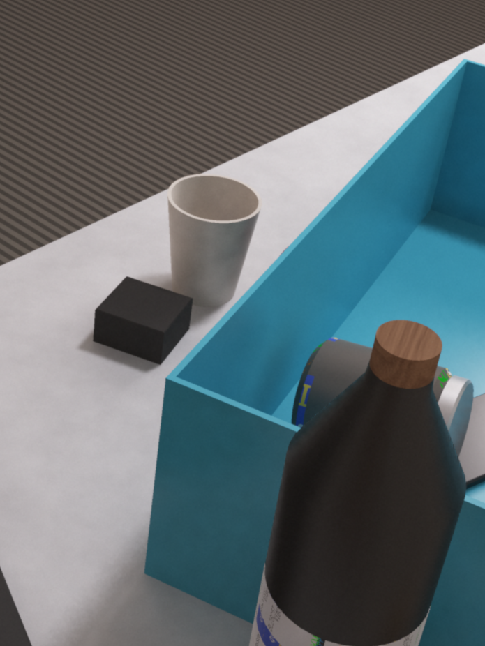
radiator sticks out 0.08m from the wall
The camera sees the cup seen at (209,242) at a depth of 1.031m.
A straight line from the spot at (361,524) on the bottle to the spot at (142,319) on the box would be 0.477m long.
